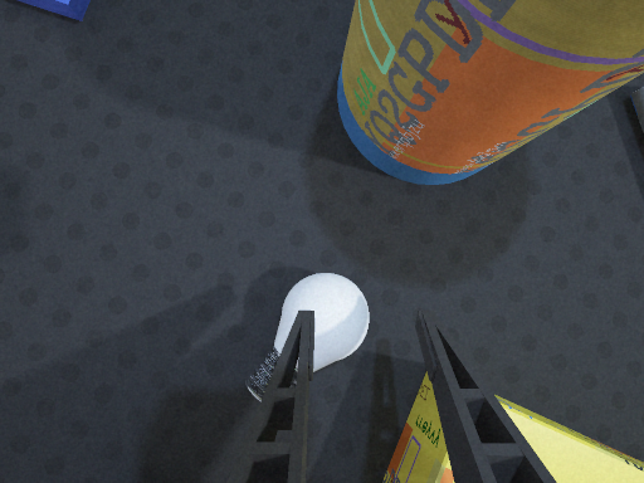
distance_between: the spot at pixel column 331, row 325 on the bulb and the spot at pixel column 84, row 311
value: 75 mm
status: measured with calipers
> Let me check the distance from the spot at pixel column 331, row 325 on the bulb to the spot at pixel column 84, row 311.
75 mm
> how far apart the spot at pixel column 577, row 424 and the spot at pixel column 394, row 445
59 mm
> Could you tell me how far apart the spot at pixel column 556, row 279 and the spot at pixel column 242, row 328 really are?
102 mm
